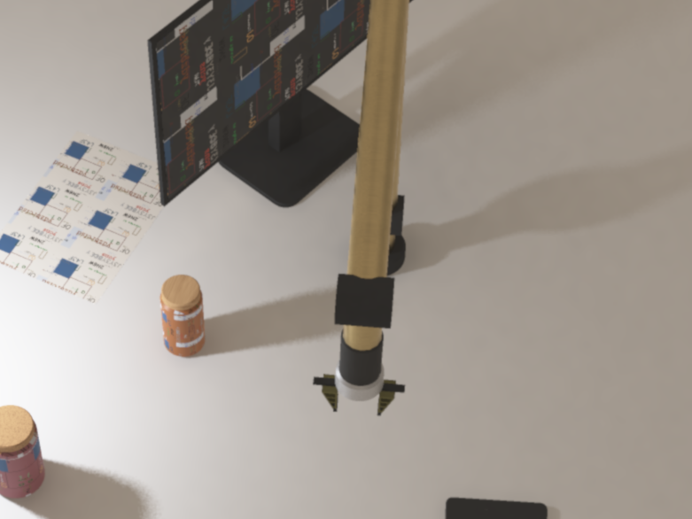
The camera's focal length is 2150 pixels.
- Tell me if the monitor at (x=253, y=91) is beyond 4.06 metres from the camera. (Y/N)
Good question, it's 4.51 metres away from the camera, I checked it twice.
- Y
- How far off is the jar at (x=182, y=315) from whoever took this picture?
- approximately 4.34 metres
